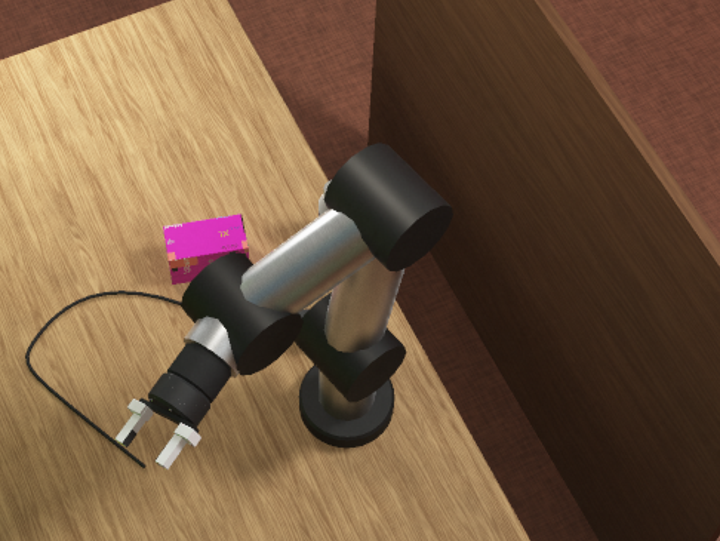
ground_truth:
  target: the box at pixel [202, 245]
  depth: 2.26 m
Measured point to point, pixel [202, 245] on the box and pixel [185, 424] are 0.5 m apart.
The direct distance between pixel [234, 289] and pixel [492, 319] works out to 1.18 m.
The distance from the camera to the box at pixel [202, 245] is 2.26 m.
